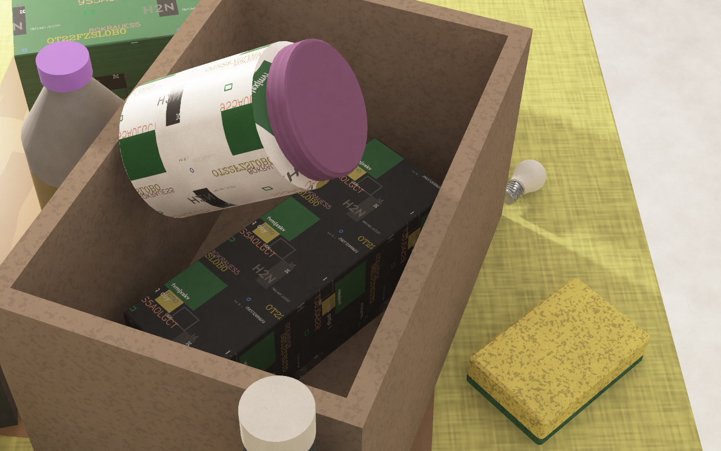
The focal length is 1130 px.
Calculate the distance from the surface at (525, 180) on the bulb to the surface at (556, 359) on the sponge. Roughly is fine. Around 16 cm.
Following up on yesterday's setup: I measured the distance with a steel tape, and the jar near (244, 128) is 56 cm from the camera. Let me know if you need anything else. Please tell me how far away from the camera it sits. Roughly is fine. 56 cm.
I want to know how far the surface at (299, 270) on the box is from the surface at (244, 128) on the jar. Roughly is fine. Around 14 cm.
